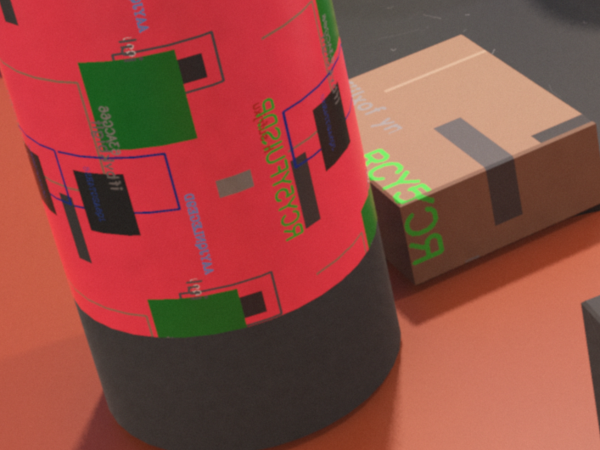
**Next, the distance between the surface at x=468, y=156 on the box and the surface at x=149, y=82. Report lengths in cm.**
14.1 cm

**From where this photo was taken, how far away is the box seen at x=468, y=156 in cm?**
55.9 cm

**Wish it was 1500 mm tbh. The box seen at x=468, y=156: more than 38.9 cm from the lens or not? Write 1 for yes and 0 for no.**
1

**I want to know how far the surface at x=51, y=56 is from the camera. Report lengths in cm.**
45.1 cm

